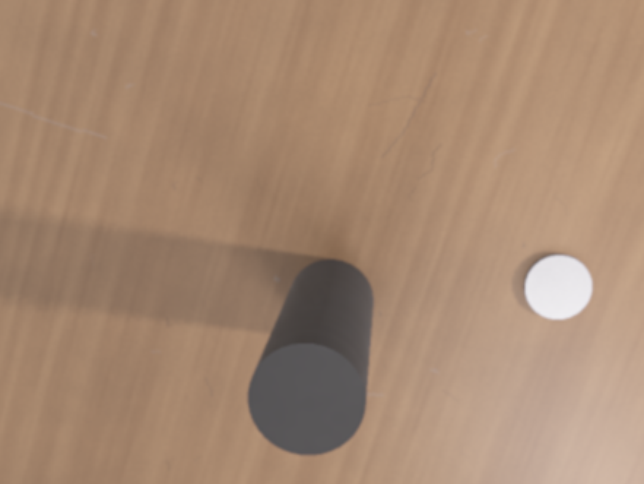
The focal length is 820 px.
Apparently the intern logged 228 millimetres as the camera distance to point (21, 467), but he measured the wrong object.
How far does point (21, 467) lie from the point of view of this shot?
Looks like 259 millimetres.
